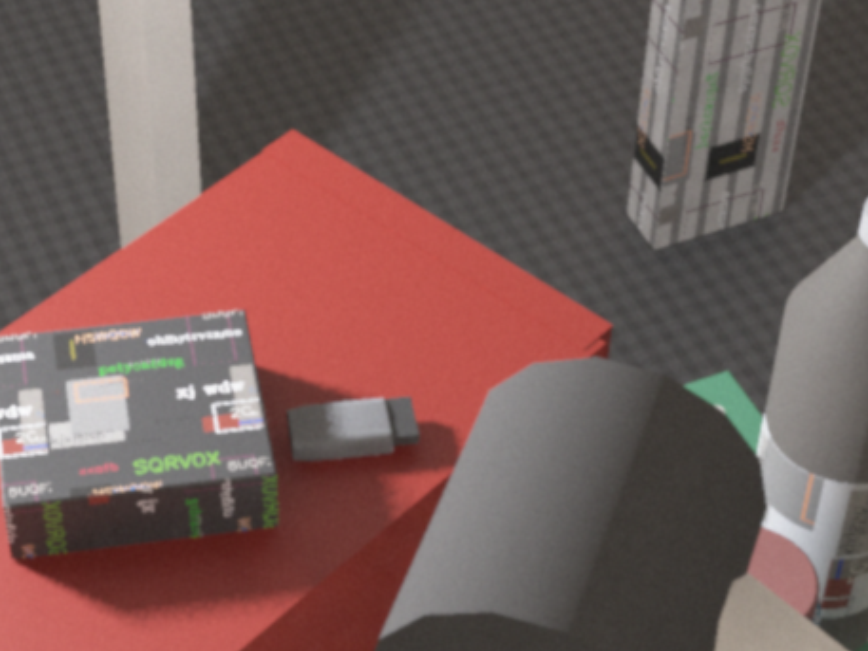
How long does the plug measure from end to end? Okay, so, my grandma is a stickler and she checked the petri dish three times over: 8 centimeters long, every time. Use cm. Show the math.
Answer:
Distance ≈ 79.7 cm
Edges: (288, 435), (415, 422)
Span in the image = √((415 − 288)² + (435 − 422)²) = 128 px
Focal length ≈ 2350 px
Real span = distance × span in the image ÷ focal length = 79.7 × 128 ÷ 2350 = 4.3 cm
